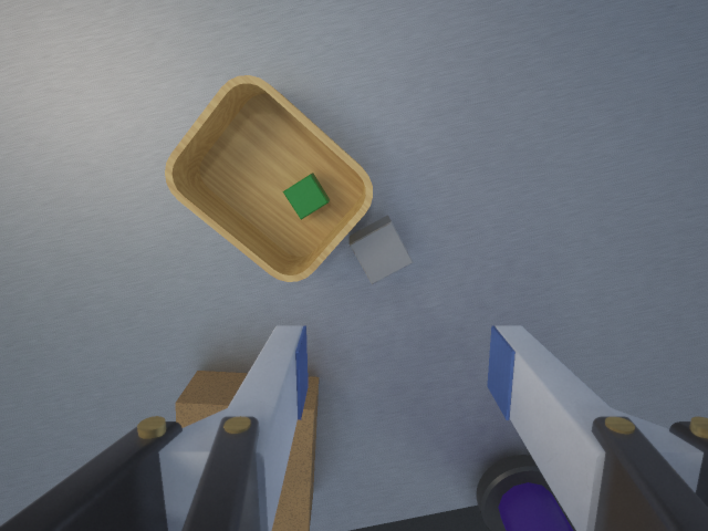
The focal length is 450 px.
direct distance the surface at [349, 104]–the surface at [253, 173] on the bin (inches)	4
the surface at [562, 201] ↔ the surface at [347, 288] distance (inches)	8
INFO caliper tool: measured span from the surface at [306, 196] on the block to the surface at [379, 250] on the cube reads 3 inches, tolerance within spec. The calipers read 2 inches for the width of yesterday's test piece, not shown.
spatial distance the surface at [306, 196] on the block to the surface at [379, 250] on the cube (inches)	3
